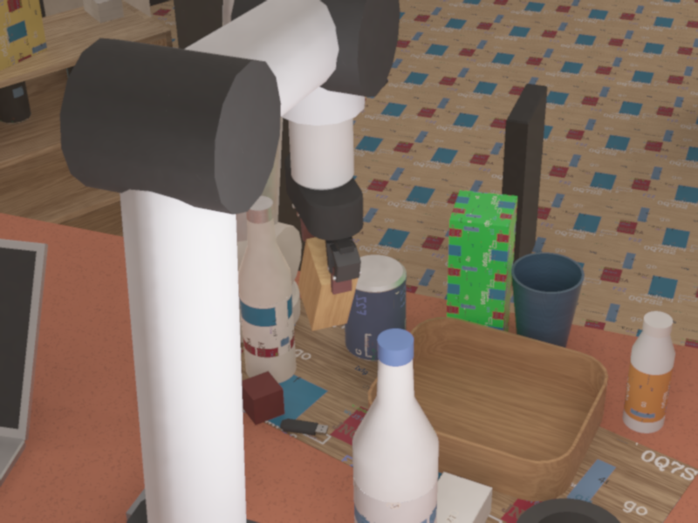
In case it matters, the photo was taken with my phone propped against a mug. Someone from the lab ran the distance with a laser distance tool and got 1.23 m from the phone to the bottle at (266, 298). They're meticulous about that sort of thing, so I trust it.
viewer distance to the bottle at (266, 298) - 1.23 m
